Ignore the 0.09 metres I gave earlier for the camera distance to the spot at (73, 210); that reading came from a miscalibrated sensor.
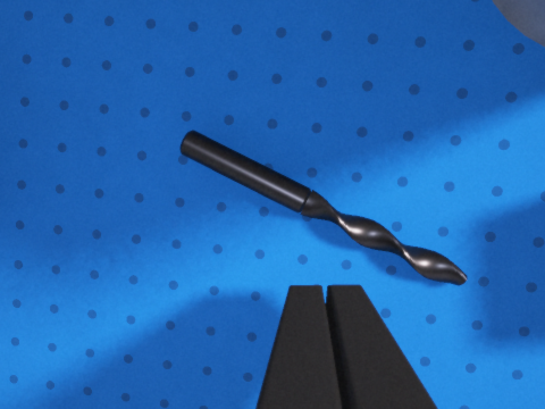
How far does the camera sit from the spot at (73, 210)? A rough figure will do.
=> 0.1 metres.
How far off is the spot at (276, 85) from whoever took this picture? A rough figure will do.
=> 0.1 metres.
